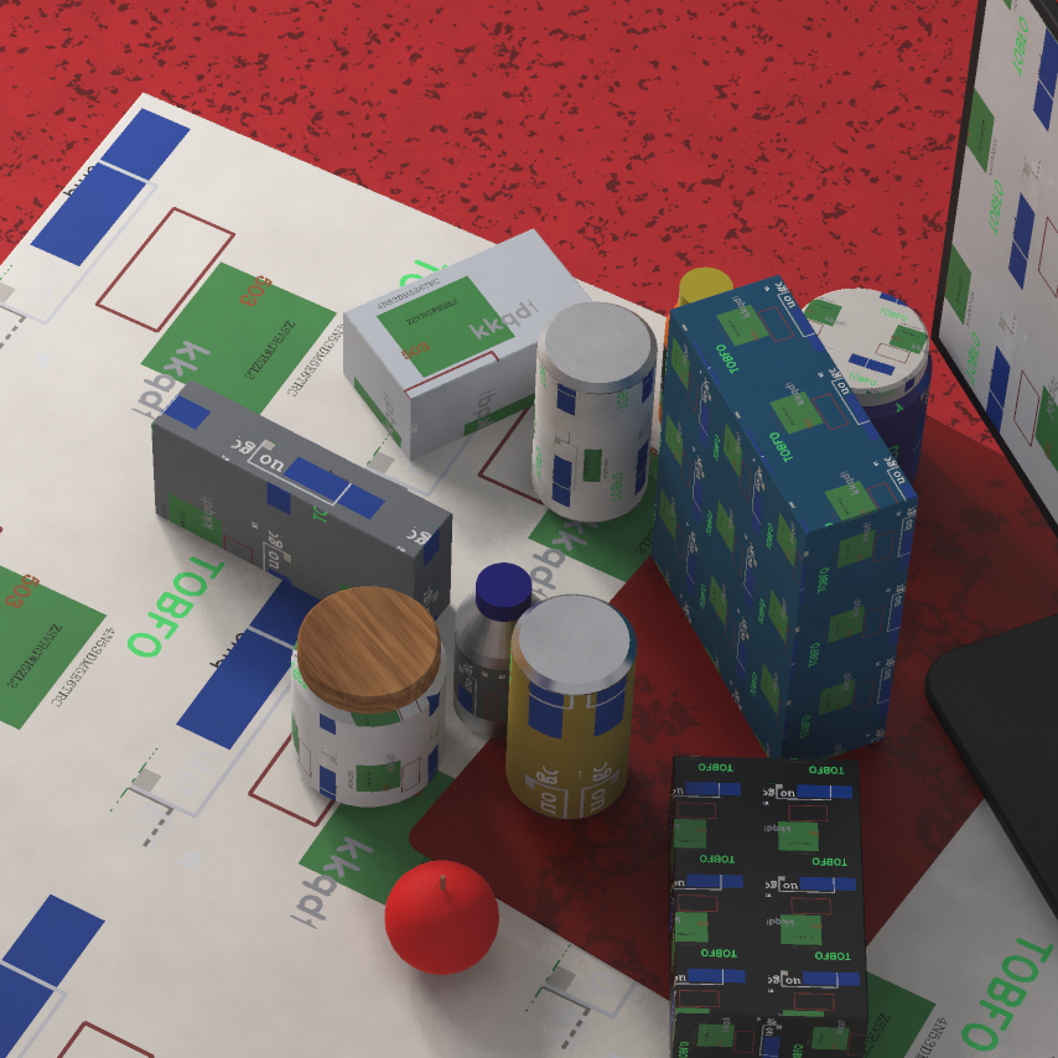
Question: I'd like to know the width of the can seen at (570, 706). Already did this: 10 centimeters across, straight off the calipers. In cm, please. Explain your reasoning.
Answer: Actual size = 10.0 cm (your figure)
There's nothing to calculate: the width is 10.0 cm.
